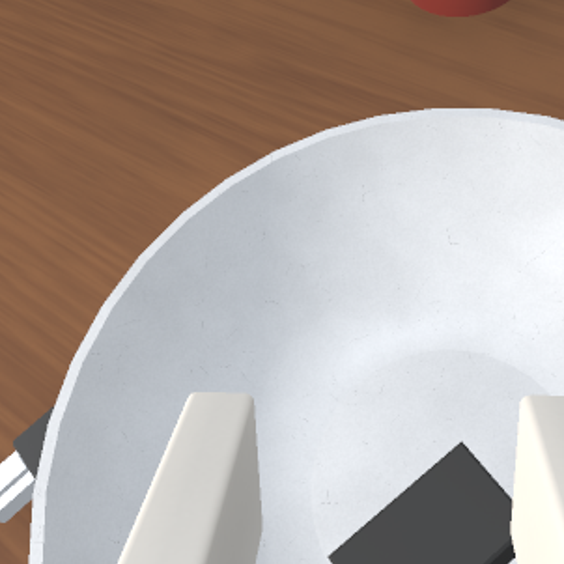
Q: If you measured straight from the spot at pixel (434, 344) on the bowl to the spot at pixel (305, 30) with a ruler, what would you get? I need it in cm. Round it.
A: about 15cm
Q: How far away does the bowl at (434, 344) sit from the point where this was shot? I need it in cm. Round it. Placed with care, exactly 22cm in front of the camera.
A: 22cm
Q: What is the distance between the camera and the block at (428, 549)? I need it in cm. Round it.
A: about 17cm
